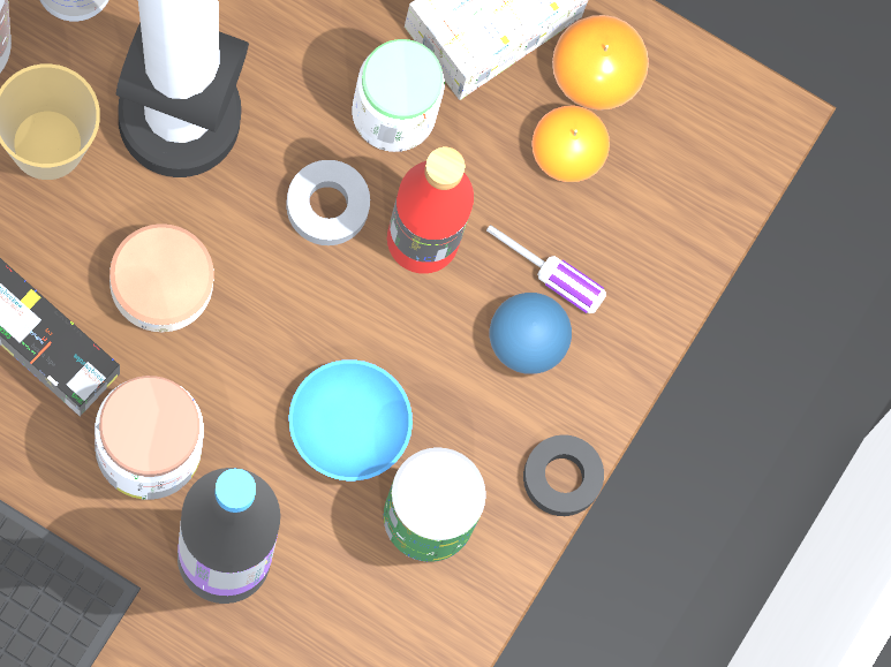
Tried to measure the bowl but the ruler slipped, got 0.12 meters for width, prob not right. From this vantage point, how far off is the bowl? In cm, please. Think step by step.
Actual span ≈ 9.9 cm
Edge pixels: (289, 419), (412, 419)
Span in pixels = 412 - 289 = 123 px
Focal length ≈ 4170 px
Distance = focal length * actual span / span in pixels = 4170 * 9.9 / 123 = 335.6 cm
